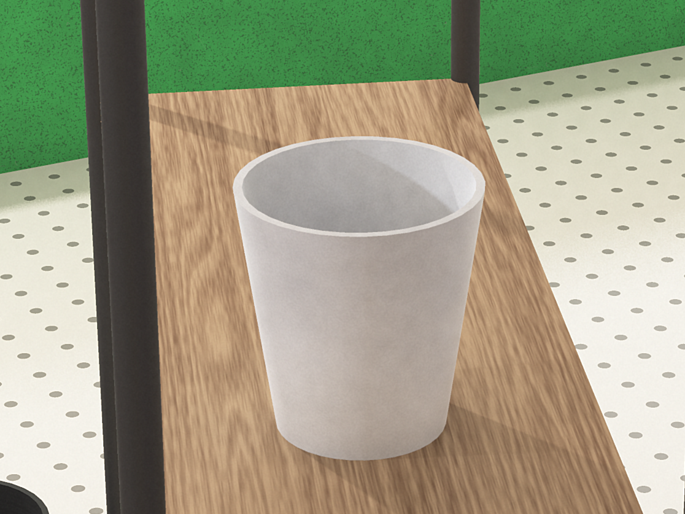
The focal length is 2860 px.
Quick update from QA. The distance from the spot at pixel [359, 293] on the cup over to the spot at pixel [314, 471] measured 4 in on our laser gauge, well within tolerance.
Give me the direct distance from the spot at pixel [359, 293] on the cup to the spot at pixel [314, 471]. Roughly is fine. 4 in.
